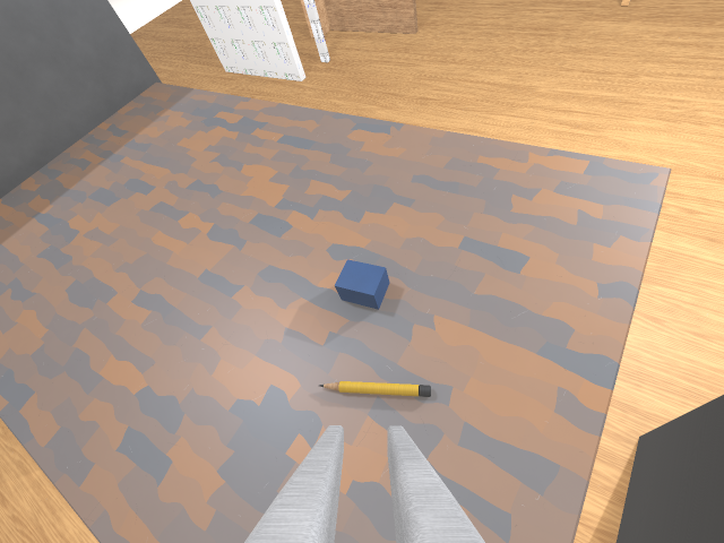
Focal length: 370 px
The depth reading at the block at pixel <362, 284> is 37.9 cm.
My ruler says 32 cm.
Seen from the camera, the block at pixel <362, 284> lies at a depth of 32 cm.
